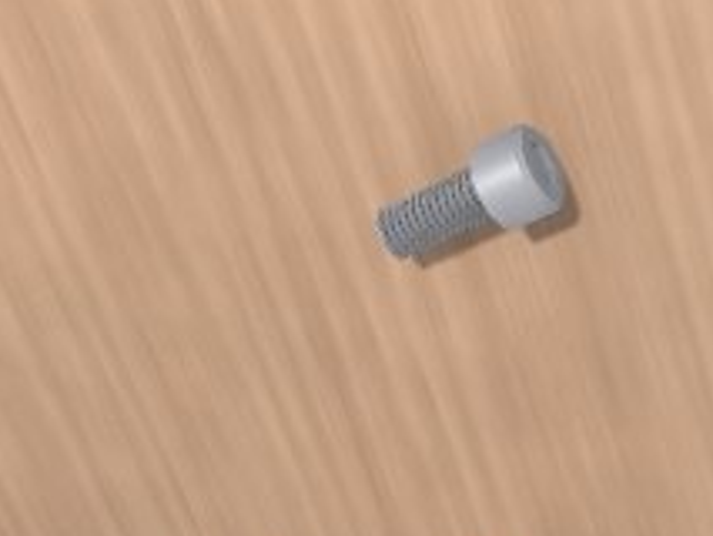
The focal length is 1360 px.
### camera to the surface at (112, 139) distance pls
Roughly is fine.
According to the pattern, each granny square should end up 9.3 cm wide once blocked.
41 cm, roughly.

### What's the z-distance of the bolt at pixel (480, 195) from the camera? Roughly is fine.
About 35 cm.

